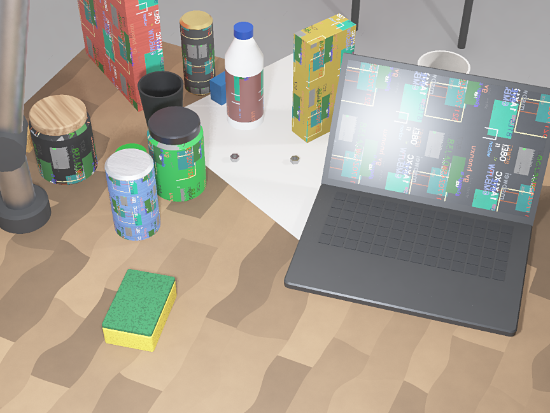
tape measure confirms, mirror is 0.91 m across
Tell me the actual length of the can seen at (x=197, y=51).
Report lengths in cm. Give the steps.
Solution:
Depth: about 155.0 cm
Endpoints: (195, 10), (199, 95)
Size in pixels = sqrt((199 - 195)^2 + (95 - 10)^2) = 85 px
Focal length: about 950 px
Actual size = depth * size in pixels / focal length = 155.0 * 85 / 950 = 13.9 cm
